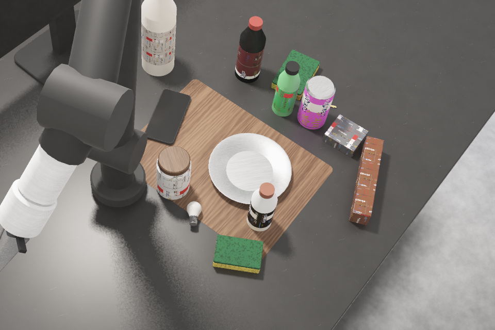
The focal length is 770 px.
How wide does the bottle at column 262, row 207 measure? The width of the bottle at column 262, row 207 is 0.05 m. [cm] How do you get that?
Actual size ≈ 5.0 cm (given)
No estimate is needed, so the answer is 5.0 cm.
